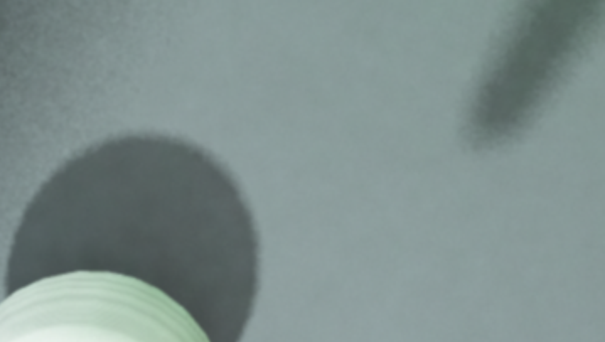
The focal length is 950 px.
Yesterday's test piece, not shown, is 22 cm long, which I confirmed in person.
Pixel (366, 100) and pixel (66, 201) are 5.3 cm apart.
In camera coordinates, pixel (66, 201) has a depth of 15.9 cm.
